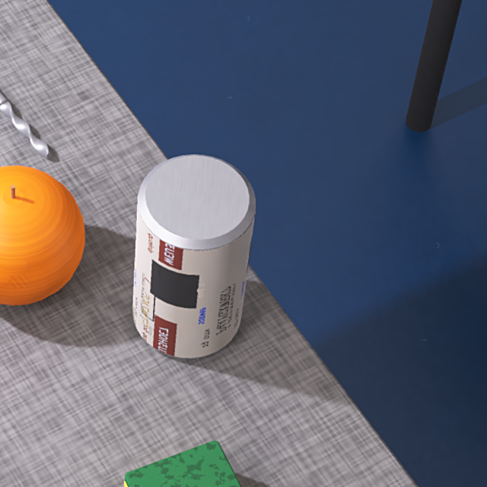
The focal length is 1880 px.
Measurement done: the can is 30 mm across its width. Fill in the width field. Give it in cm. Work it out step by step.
Physical span = 3.0 cm (from the question)
No estimate is needed, so the answer is 3.0 cm.
